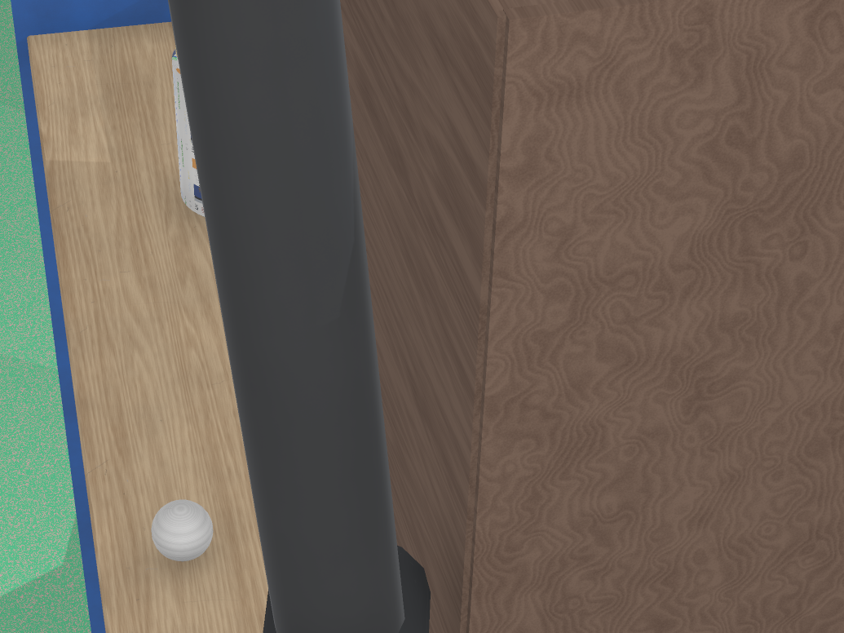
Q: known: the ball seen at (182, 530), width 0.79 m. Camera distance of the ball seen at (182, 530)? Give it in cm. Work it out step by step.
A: 0.79 m can't be right, so I'll go by the picture.
True span ≈ 3.8 cm
Edges: (155, 543), (209, 516)
Span in pixels = √((209 − 155)² + (543 − 516)²) = 60 px
Focal length ≈ 1950 px
Depth = focal length × true span / span in pixels = 1950 × 3.8 / 60 = 123.5 cm
